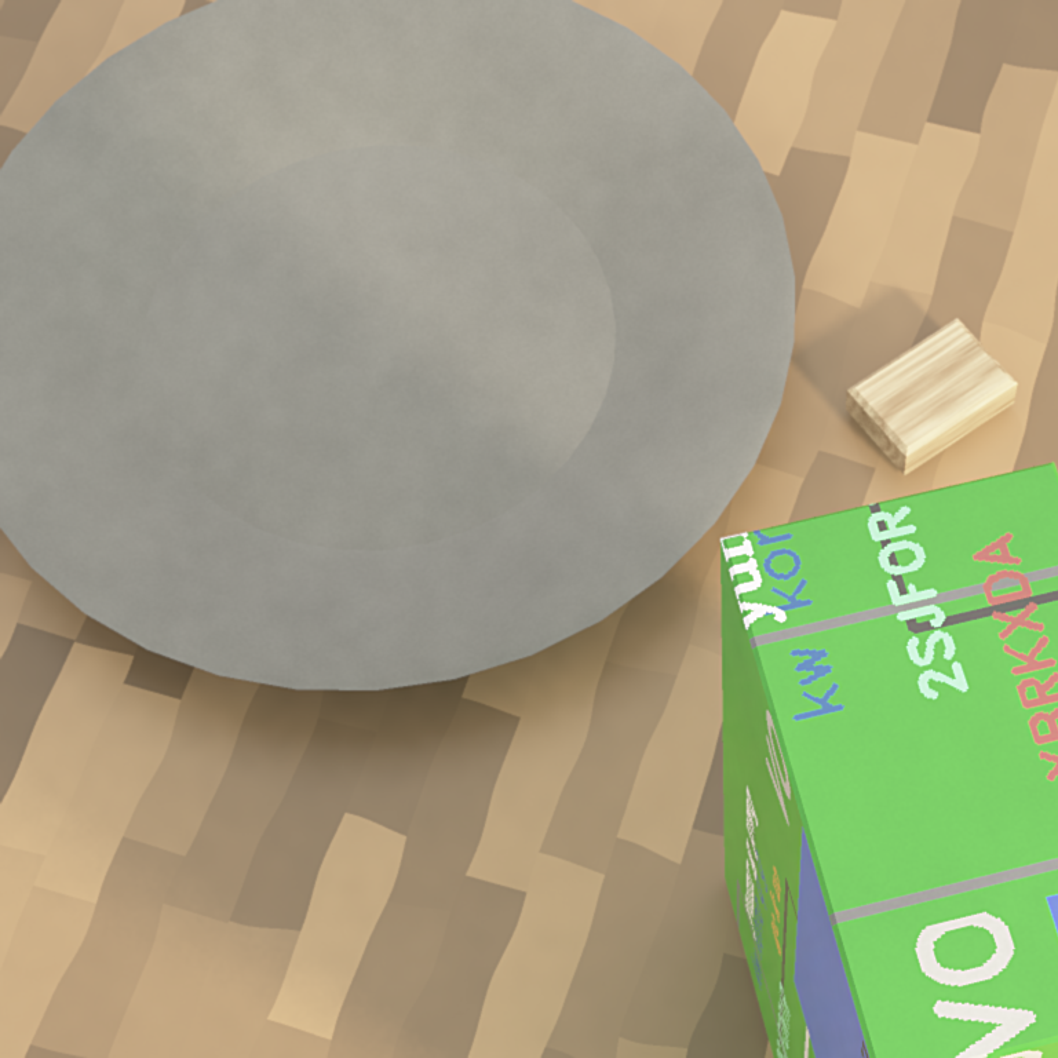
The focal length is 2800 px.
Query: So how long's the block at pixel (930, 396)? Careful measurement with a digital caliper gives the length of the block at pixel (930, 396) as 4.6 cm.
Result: 4.6 cm.
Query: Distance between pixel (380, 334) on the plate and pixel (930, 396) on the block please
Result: 17.7 cm.
